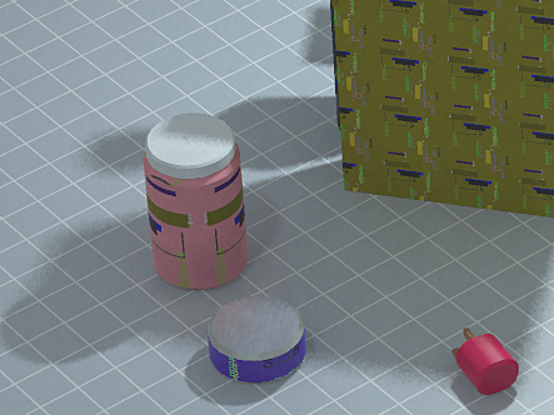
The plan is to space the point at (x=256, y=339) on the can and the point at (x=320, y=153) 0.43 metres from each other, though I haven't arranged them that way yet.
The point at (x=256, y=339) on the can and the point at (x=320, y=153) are 0.31 metres apart.
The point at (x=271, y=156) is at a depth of 3.48 metres.
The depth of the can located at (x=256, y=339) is 3.22 metres.
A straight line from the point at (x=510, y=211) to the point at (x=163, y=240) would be 0.33 metres long.
